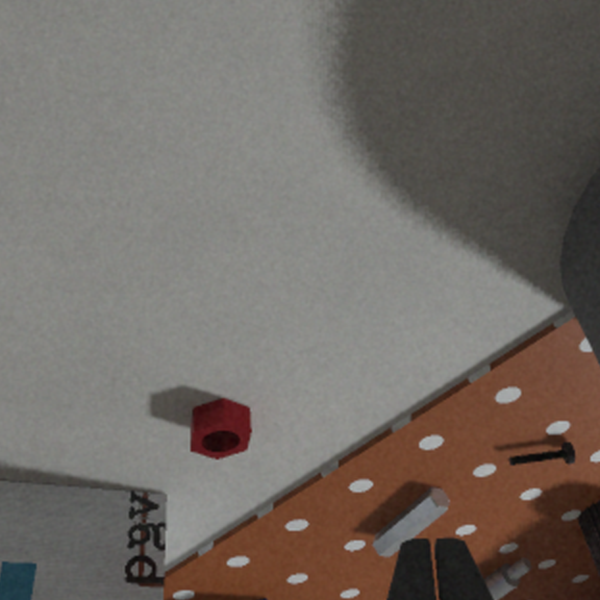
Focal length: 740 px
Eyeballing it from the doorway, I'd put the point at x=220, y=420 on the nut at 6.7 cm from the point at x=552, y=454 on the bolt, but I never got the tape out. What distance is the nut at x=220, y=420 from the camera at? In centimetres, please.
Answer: 20.8 cm
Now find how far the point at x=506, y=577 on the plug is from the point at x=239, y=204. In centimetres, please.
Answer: 22.5 cm
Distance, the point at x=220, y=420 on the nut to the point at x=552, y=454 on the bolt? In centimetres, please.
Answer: 11.5 cm
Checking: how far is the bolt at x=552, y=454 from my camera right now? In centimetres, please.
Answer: 24.5 cm
